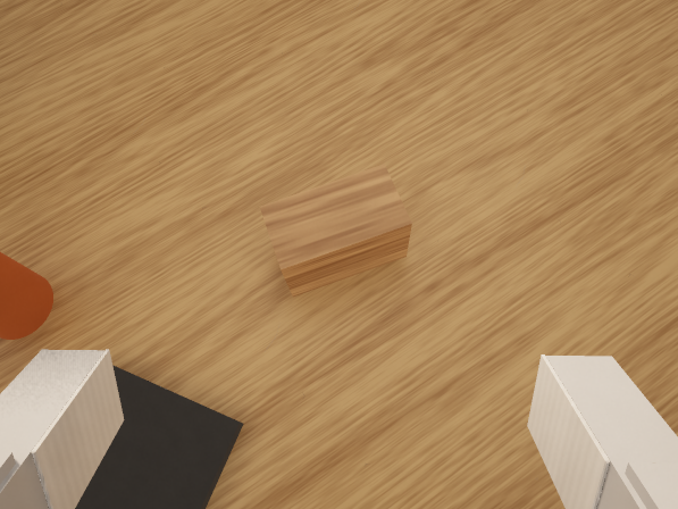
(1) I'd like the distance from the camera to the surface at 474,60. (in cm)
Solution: 29.9 centimetres.
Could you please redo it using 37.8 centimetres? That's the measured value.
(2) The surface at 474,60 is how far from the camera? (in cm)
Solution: 37.8 centimetres.
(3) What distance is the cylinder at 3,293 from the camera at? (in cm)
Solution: 28.1 centimetres.
